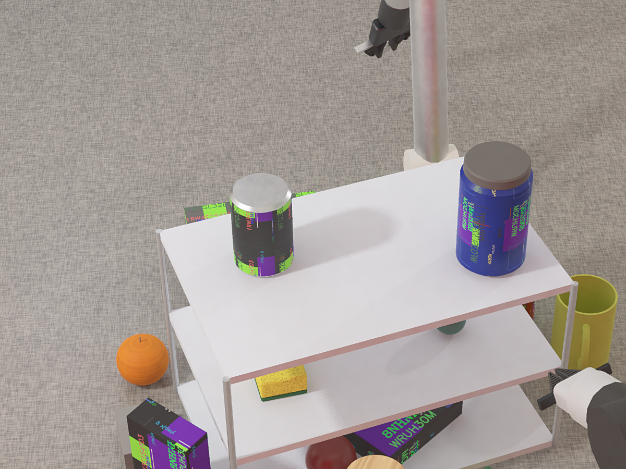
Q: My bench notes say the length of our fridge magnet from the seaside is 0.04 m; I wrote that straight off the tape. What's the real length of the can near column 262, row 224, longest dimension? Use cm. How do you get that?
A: Distance ~ 181.1 cm
Edge pixels: (259, 173), (265, 276)
Size in the image = sqrt((265 - 259)**2 + (276 - 173)**2) = 103 px
Focal length ~ 1500 px
Real size = distance * size in the image / focal length = 181.1 * 103 / 1500 = 12.4 cm
